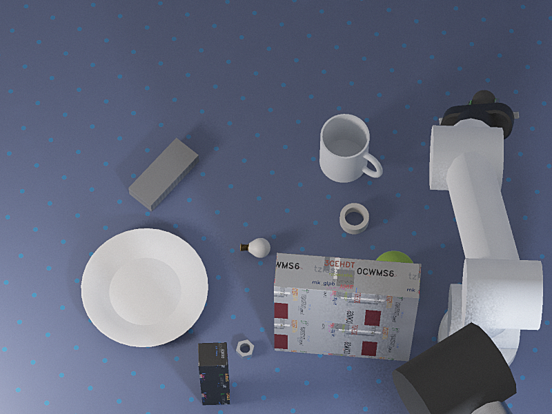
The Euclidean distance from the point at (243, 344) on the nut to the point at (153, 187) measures 0.3 meters.
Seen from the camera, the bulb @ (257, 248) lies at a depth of 3.59 meters.
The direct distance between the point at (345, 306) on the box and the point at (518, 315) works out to 0.34 meters.
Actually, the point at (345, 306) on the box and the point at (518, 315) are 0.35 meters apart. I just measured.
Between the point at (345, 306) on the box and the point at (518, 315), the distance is 0.35 meters.
